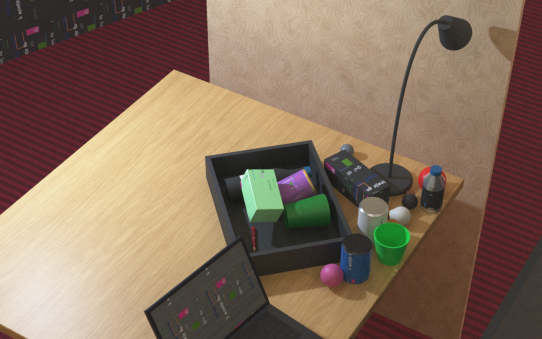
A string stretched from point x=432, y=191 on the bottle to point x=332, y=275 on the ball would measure 1.3 feet.
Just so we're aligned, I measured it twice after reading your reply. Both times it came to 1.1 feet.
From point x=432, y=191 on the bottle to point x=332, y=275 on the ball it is 1.1 feet.
